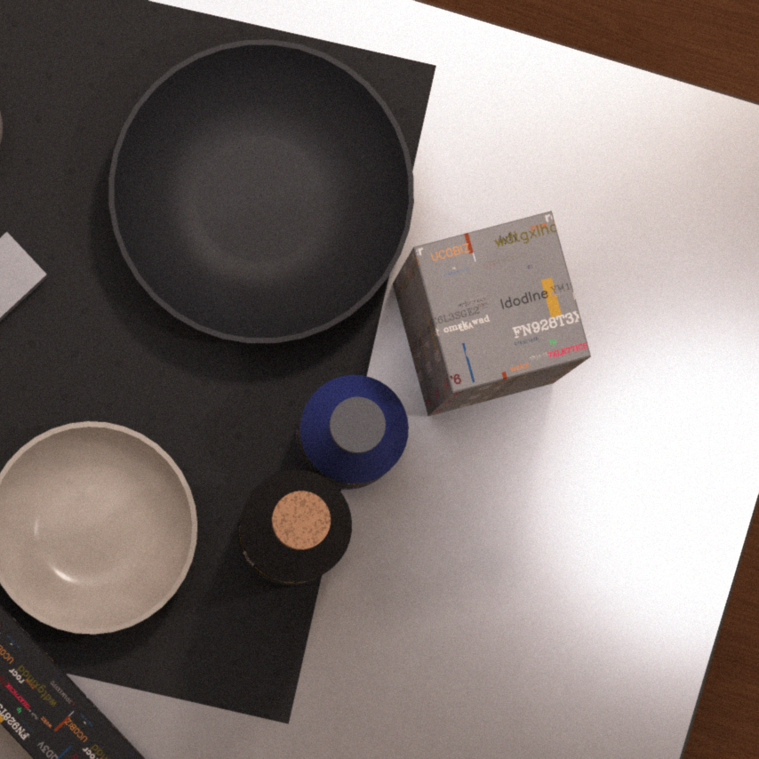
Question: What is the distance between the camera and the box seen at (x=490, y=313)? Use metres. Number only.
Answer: 2.11

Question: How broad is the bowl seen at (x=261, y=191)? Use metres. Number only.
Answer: 0.17

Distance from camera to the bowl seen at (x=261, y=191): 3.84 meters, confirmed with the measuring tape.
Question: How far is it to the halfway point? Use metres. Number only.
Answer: 1.92

